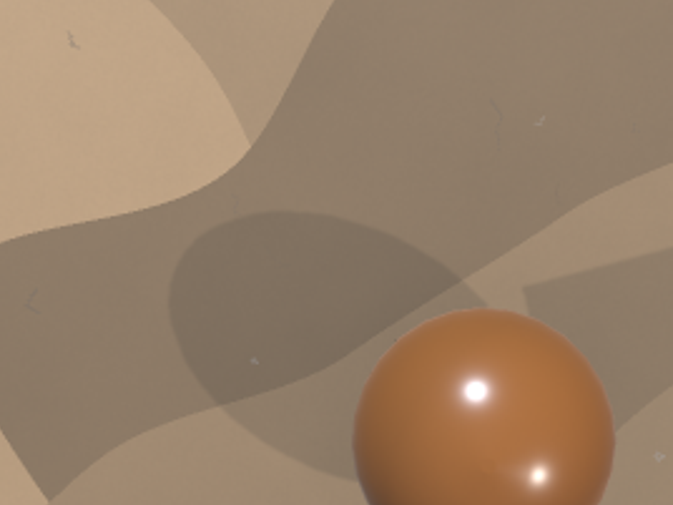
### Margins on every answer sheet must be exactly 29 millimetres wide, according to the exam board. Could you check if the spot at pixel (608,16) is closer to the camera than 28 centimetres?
yep

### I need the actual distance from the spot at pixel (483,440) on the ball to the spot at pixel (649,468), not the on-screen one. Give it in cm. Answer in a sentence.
A string stretched from the spot at pixel (483,440) on the ball to the spot at pixel (649,468) would measure 5.1 centimetres.

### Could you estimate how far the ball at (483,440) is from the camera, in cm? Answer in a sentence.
The scene depth at the ball at (483,440) is 19.1 centimetres.

